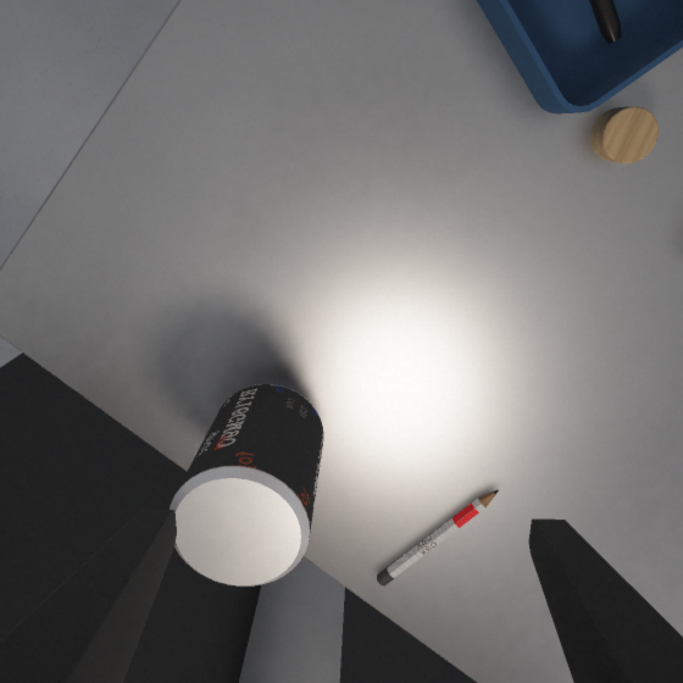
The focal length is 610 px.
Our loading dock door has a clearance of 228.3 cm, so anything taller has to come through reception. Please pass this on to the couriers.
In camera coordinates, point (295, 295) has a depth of 38.1 cm.
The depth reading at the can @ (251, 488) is 30.1 cm.
